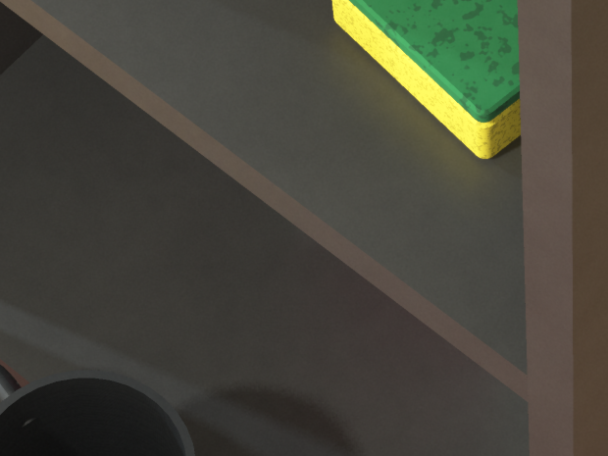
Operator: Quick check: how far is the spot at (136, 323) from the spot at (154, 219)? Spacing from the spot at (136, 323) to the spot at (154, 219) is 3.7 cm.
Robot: 3.7 cm
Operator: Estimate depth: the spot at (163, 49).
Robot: 98.1 cm
